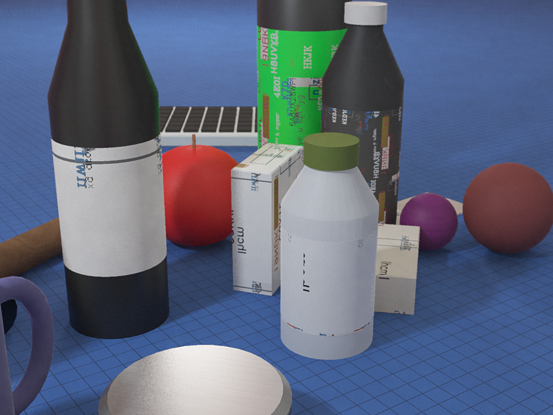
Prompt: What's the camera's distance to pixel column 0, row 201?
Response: Approximately 685 millimetres

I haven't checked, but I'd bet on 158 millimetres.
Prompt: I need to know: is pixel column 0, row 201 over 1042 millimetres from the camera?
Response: Nope

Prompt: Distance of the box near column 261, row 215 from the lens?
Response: Approximately 498 millimetres

